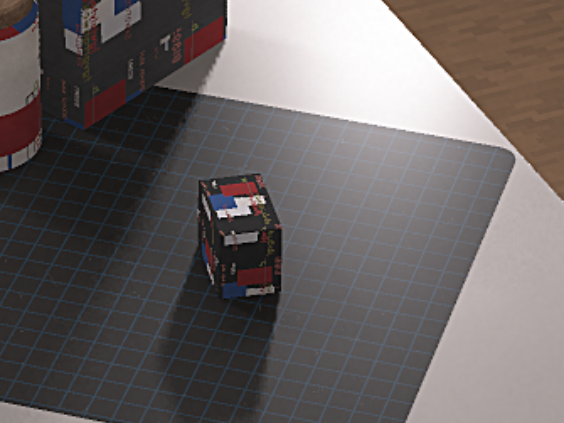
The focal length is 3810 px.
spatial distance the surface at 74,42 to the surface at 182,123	0.1m.
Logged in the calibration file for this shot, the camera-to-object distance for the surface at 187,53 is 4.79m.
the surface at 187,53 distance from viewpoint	4.79m.
